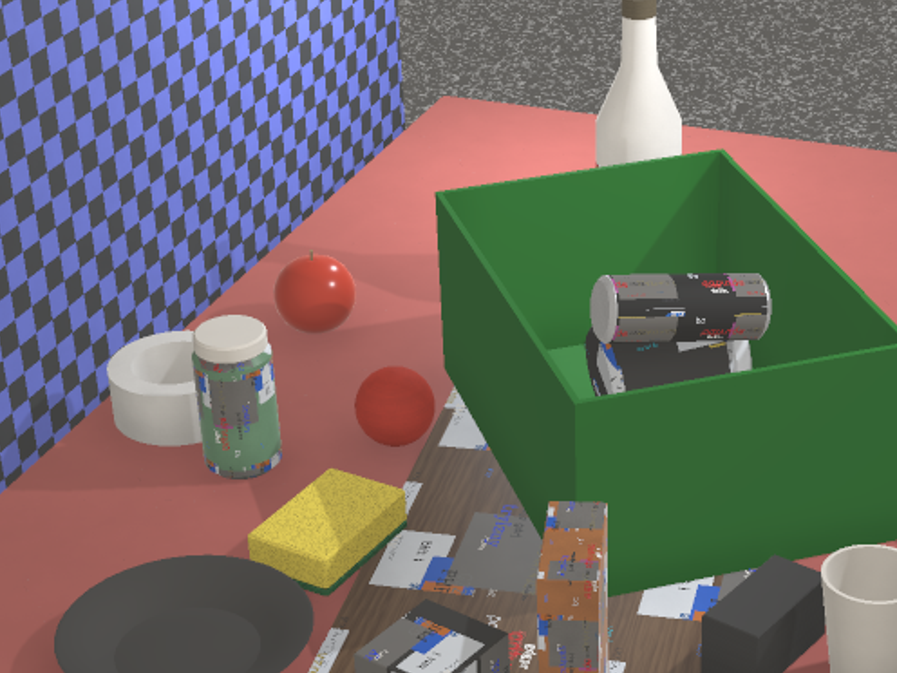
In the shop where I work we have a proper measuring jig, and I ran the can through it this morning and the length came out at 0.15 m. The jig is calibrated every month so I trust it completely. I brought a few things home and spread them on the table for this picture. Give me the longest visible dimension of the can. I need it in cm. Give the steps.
Physical span: about 15.0 cm (given)
No estimate is needed, so the answer is 15.0 cm.
